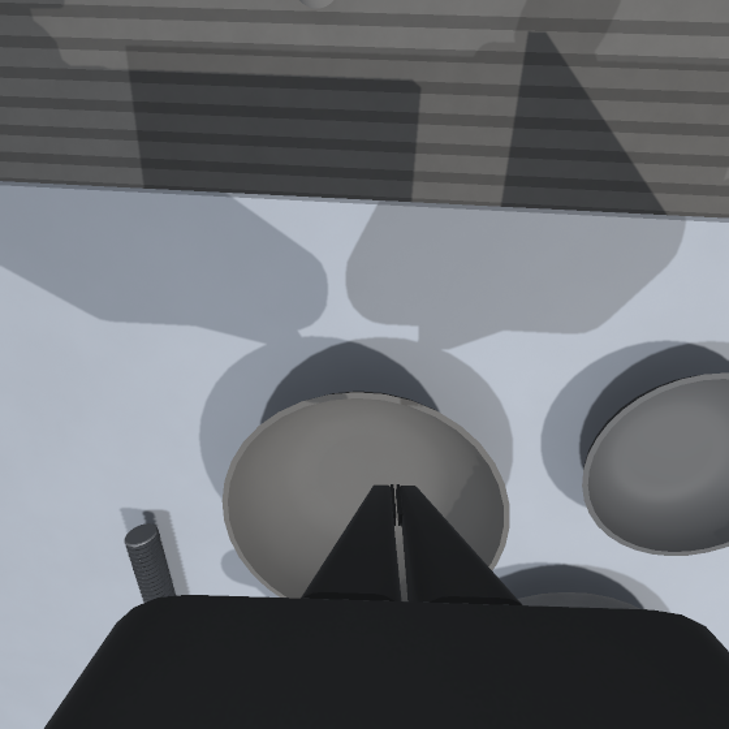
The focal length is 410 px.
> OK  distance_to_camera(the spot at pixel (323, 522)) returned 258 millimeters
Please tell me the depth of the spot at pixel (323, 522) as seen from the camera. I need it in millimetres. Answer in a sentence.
Seen from the camera, the spot at pixel (323, 522) lies at a depth of 258 millimeters.
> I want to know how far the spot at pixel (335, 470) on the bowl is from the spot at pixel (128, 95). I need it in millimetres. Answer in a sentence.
Measured point to point, the spot at pixel (335, 470) on the bowl and the spot at pixel (128, 95) are 889 millimeters apart.
